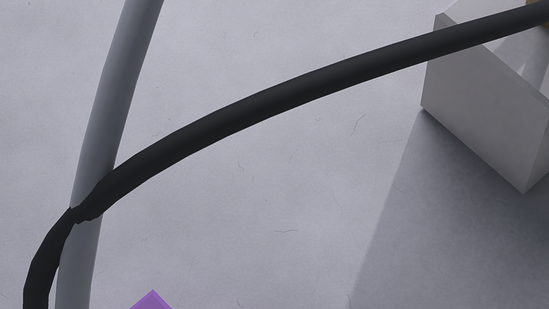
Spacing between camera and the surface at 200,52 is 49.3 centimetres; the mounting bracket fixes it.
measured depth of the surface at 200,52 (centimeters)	49.3
